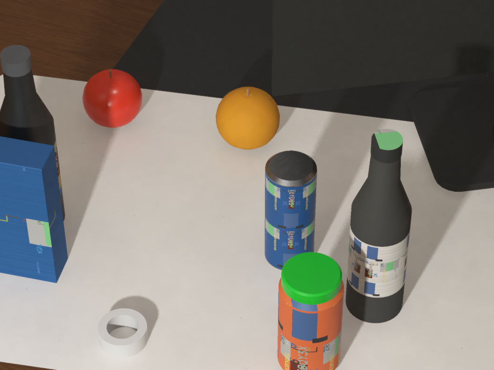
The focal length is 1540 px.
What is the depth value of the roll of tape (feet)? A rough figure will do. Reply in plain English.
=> 5 feet from the camera.
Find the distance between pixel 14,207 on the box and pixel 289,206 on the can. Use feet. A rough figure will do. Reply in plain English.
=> Just about 1 foot.
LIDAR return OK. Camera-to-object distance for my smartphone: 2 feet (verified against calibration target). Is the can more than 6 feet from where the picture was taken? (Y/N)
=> N
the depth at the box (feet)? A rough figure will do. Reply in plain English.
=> It's about 5 feet away.
